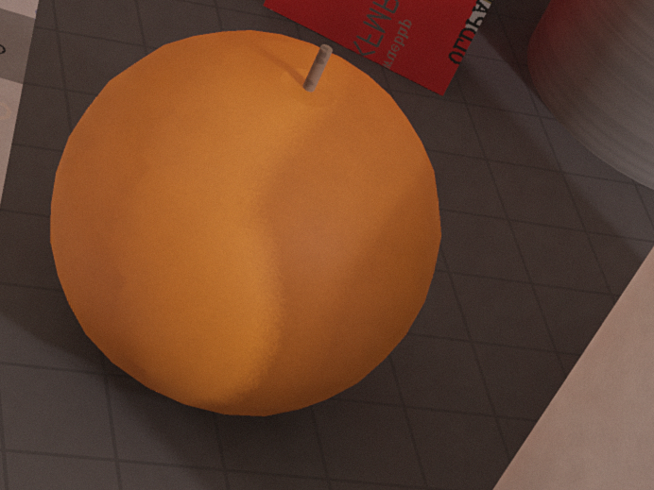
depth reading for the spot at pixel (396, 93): 52.1 cm
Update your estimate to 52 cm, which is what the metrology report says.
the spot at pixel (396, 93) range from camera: 52 cm
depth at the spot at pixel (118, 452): 38.7 cm
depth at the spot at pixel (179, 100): 36.5 cm
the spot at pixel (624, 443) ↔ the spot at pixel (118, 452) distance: 11.7 cm
